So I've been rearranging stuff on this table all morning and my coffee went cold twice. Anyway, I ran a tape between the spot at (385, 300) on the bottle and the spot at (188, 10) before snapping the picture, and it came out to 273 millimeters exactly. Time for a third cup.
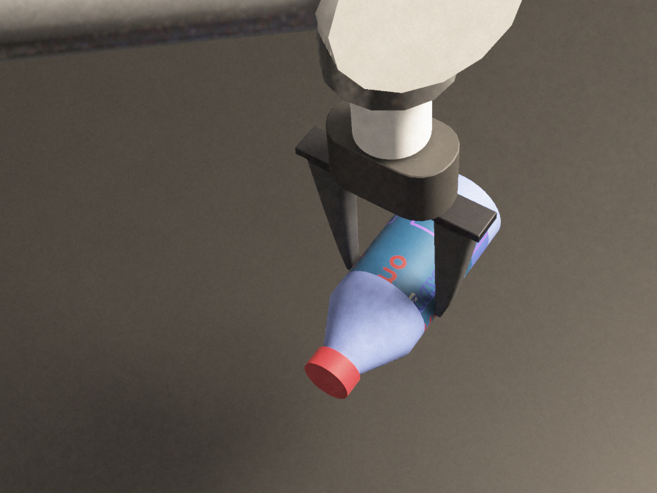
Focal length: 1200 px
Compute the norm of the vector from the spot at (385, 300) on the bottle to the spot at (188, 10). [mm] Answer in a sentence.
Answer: The answer is 273 millimeters.
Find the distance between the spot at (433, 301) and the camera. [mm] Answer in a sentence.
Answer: The camera is 706 millimeters from the spot at (433, 301).
